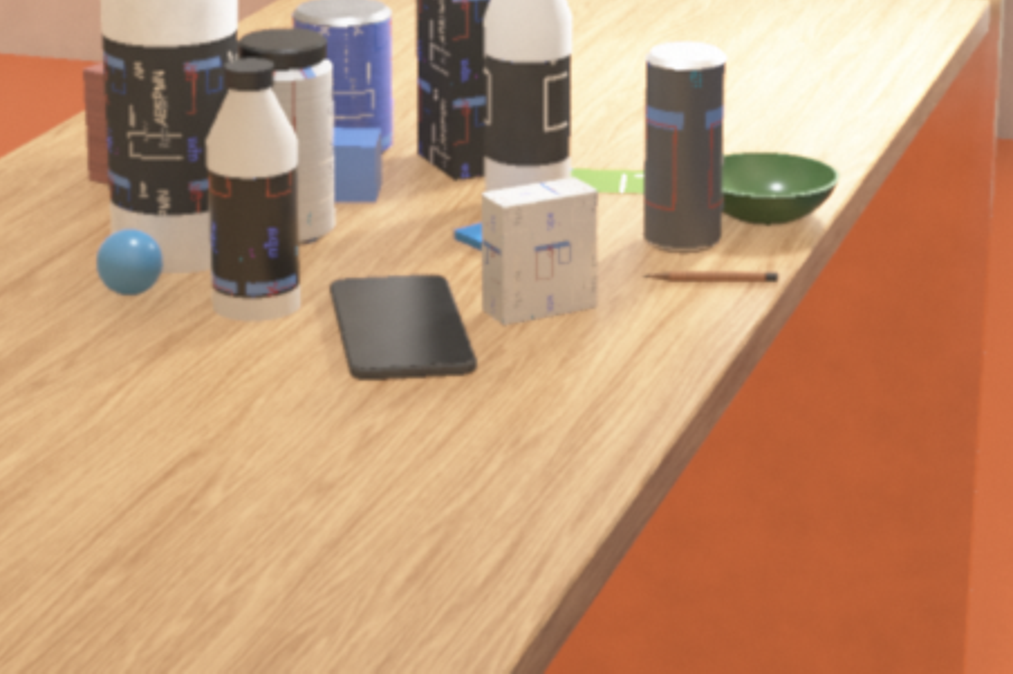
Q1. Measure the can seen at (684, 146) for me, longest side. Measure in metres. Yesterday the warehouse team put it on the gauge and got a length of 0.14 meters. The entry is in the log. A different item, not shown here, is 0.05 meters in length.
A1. 0.14 meters

